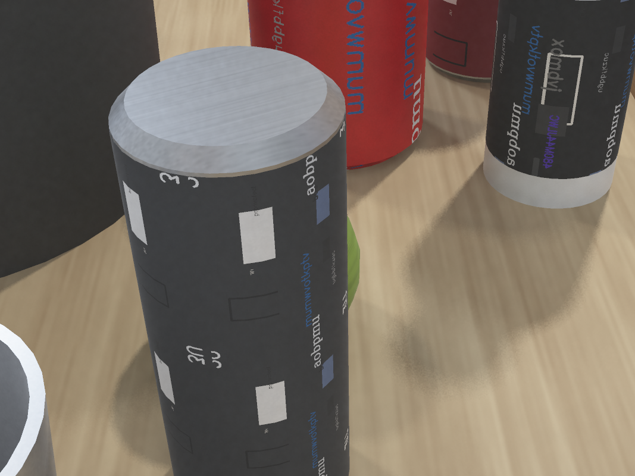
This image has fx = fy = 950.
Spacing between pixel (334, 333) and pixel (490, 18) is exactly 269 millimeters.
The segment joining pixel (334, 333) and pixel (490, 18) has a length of 269 millimeters.
